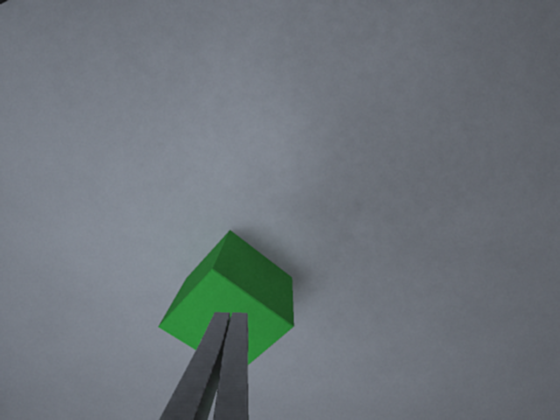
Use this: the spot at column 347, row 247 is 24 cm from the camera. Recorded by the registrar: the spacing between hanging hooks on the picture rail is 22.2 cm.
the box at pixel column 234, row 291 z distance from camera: 18.4 cm
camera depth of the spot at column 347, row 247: 24 cm
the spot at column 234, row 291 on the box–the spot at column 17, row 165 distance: 20.8 cm
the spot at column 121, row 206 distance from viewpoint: 23 cm
